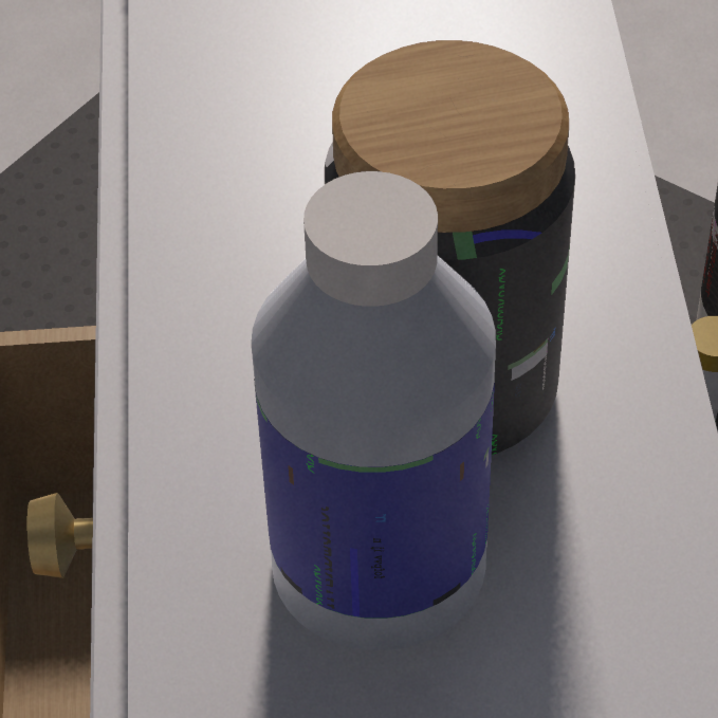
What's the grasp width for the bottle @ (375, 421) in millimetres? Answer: 56 mm
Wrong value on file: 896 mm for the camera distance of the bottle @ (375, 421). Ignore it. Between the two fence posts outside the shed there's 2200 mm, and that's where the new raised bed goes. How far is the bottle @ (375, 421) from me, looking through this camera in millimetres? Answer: 457 mm
